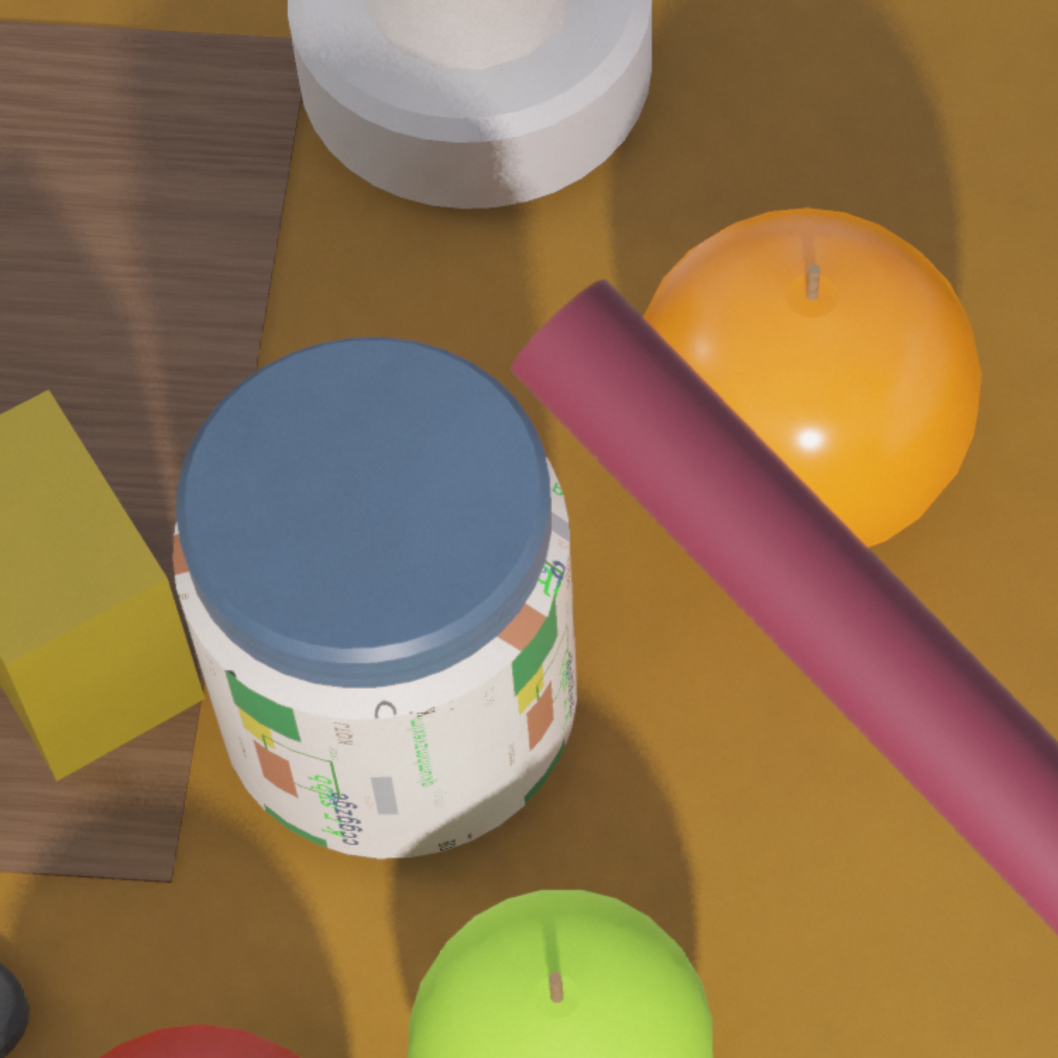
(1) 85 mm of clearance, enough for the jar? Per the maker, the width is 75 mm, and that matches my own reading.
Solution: Yes.
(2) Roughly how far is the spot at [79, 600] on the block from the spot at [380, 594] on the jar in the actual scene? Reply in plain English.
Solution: It comes to 76 mm.
